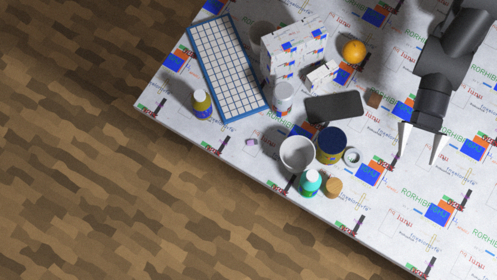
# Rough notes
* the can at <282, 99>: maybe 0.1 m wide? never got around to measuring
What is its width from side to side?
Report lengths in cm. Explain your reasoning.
Distance ≈ 173.0 cm
Edges: (272, 98), (292, 100)
Size in pixels = sqrt((292 - 272)^2 + (100 - 98)^2) = 20 px
Focal length ≈ 690 px
True size = distance * size in pixels / focal length = 173.0 * 20 / 690 = 5.0 cm
